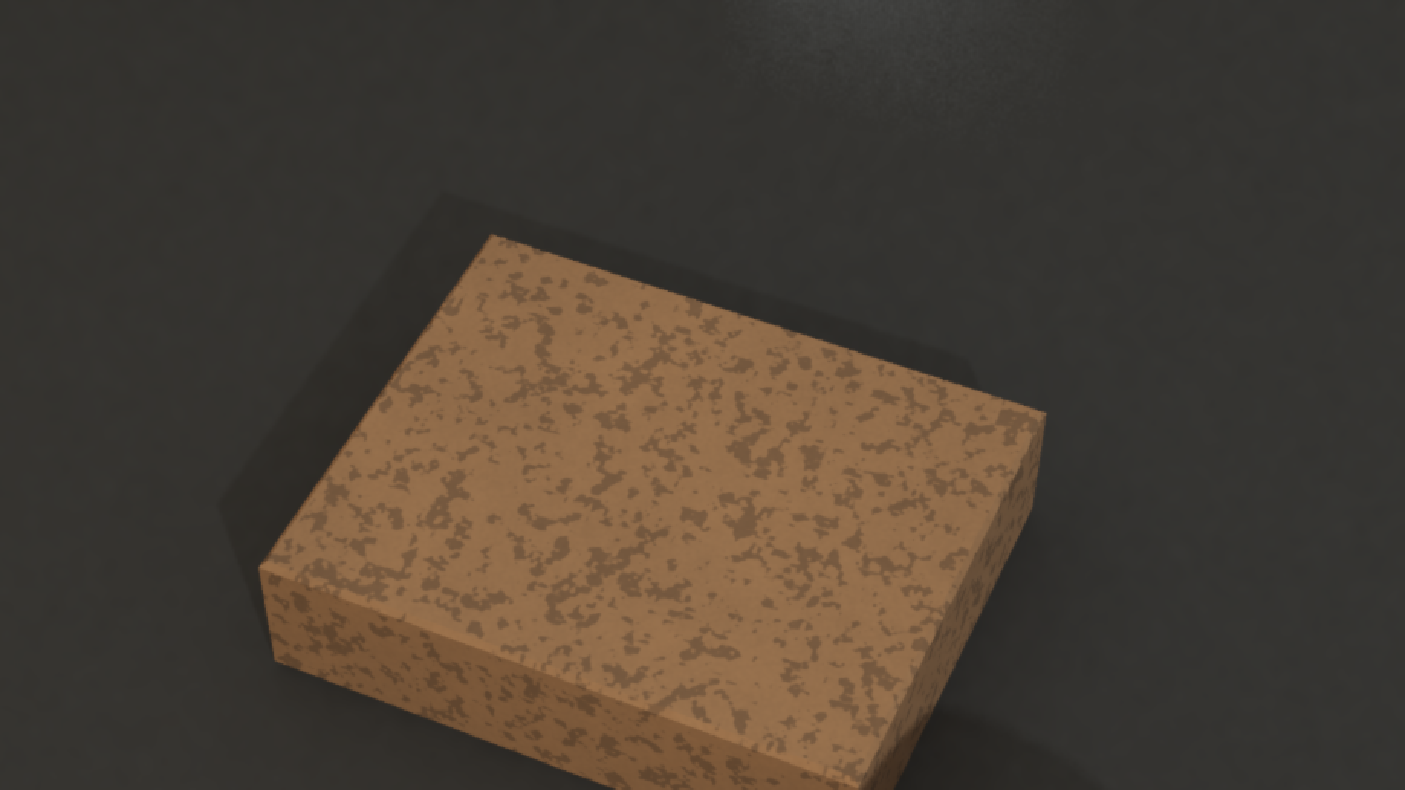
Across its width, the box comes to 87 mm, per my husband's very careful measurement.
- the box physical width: 87 mm.
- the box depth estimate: 382 mm.
